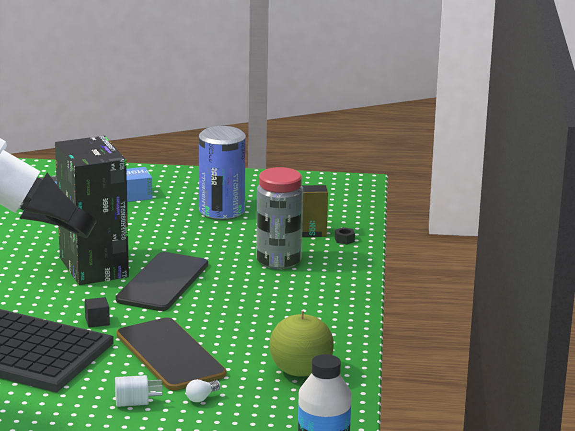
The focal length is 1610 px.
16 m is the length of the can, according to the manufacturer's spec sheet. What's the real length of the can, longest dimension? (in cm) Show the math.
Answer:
16 m can't be right, so I'll go by the picture.
Distance from the camera ≈ 228.9 cm
Edge pixels: (222, 126), (222, 220)
Apparent size = 220 - 126 = 94 px
Real size = distance from the camera × apparent size / focal length = 228.9 × 94 / 1610 = 13.4 cm
